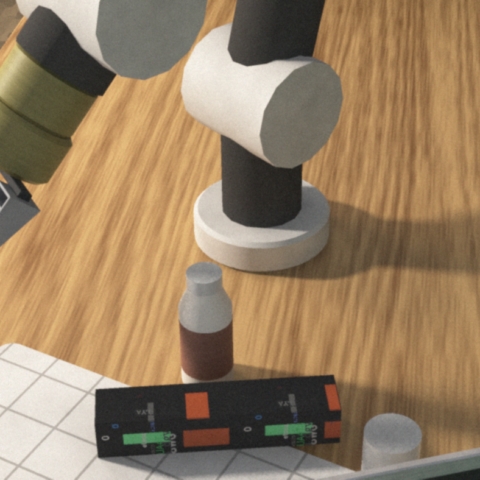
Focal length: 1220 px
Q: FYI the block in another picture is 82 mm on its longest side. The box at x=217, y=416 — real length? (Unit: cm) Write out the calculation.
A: Distance ≈ 96.0 cm
Edge pixels: (94, 423), (340, 408)
Apparent span = √((340 − 94)² + (423 − 408)²) = 246 px
True span = distance × apparent span / focal length = 96.0 × 246 / 1220 = 19.4 cm
